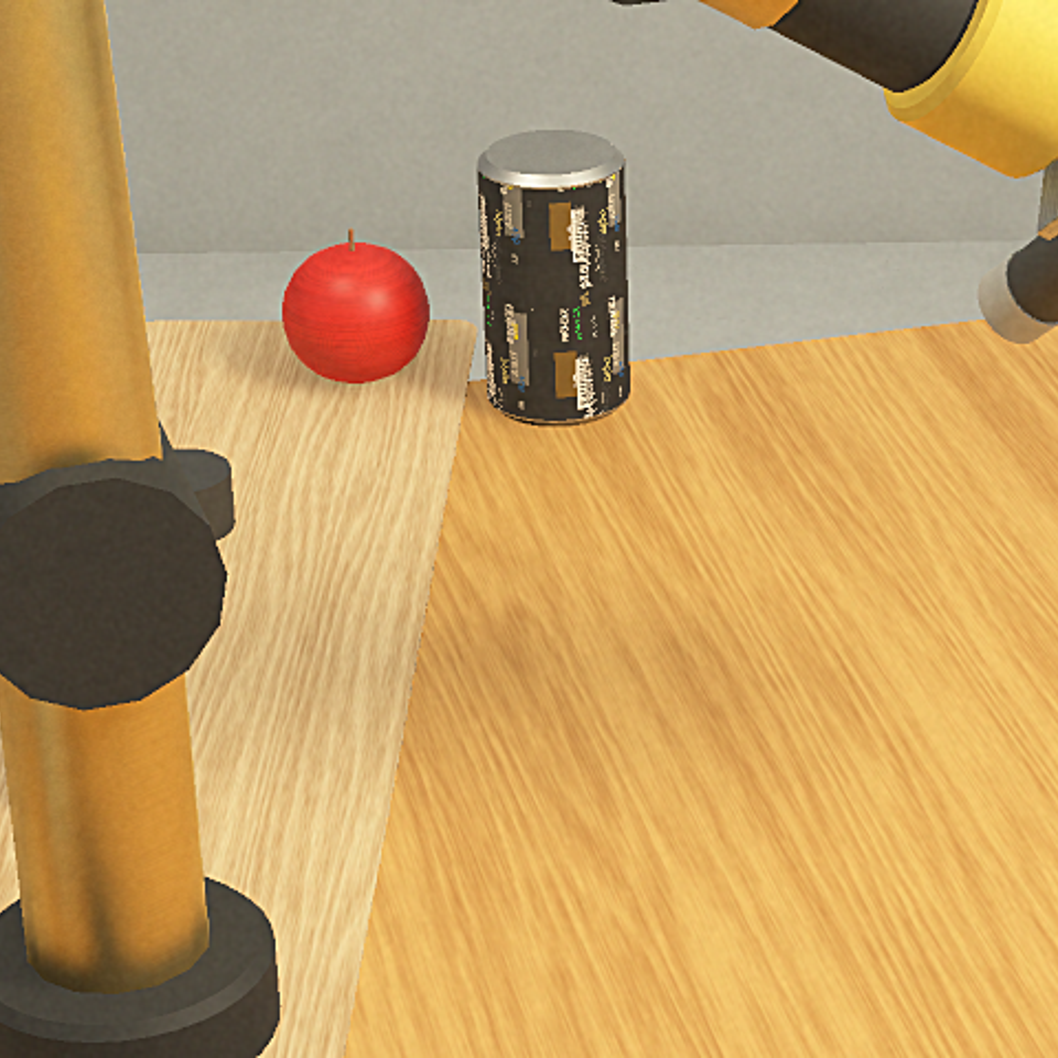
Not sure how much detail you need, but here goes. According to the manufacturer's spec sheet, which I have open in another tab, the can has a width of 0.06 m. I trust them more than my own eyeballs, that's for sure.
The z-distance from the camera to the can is 1.48 m.
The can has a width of 0.06 m.
